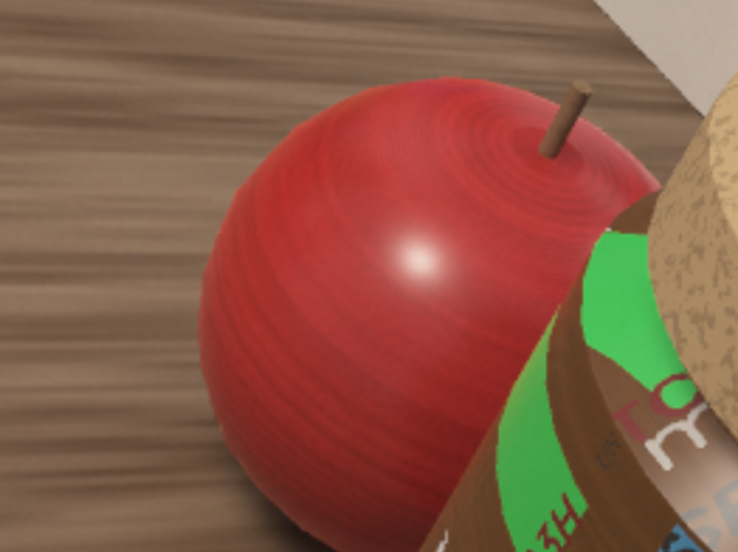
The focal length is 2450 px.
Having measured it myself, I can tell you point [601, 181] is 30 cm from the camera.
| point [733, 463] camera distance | 19 cm |
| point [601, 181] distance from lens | 30 cm |
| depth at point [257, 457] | 30 cm |
